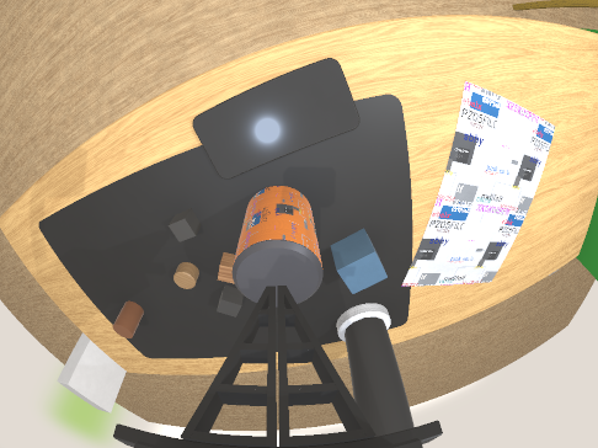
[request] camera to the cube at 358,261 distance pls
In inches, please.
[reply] 11
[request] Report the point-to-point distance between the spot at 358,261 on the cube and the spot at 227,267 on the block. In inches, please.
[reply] 6.1
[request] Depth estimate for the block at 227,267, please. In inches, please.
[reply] 12
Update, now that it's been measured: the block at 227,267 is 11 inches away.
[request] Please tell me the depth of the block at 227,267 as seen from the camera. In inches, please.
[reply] 11
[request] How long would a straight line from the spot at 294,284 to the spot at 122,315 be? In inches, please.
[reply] 12.1
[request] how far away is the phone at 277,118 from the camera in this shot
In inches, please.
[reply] 8.5
